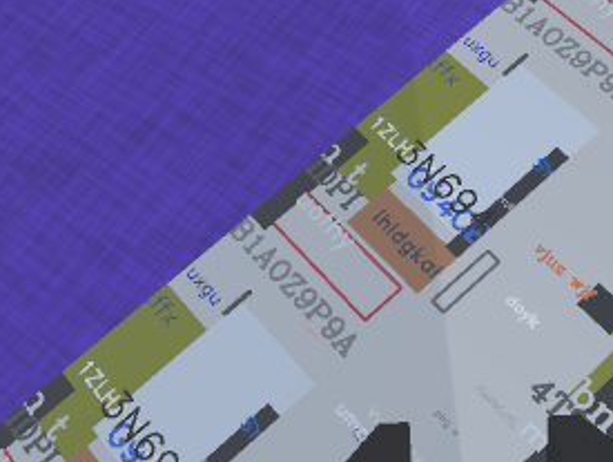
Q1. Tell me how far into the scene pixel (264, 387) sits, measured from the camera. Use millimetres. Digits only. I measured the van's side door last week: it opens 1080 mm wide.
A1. 211

